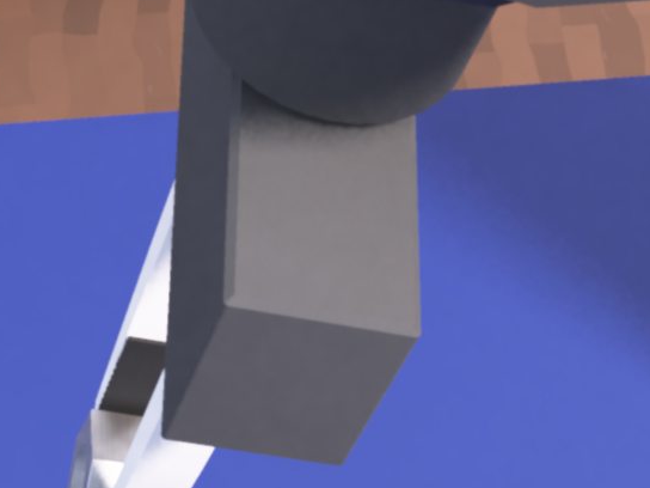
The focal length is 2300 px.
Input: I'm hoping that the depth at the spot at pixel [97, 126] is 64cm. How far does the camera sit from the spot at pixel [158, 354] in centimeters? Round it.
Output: approximately 52cm
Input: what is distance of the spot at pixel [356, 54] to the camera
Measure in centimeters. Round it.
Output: approximately 37cm
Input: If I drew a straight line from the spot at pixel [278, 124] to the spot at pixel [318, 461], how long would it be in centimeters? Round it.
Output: approximately 6cm
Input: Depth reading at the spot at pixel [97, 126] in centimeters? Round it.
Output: approximately 76cm
